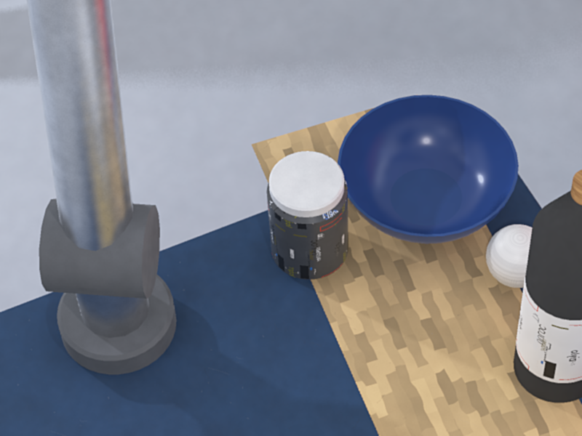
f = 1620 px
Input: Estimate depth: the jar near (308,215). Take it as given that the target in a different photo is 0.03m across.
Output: Around 1.64m.
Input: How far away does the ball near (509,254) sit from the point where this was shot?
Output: Around 1.67m.
